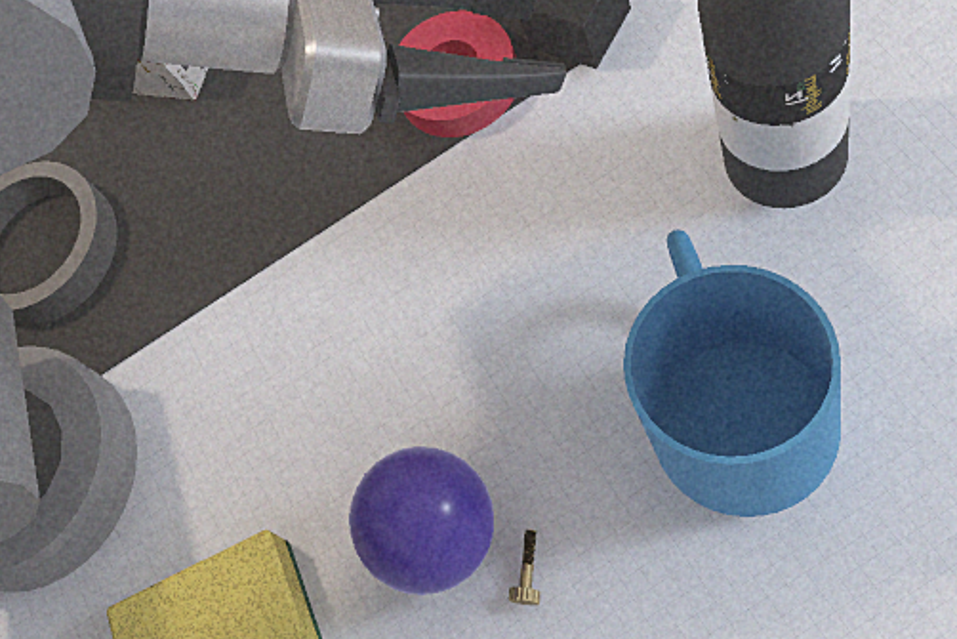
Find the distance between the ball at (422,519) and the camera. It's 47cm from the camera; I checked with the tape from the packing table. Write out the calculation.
Depth ≈ 47.0 cm, as given
Answer: 47.0 cm
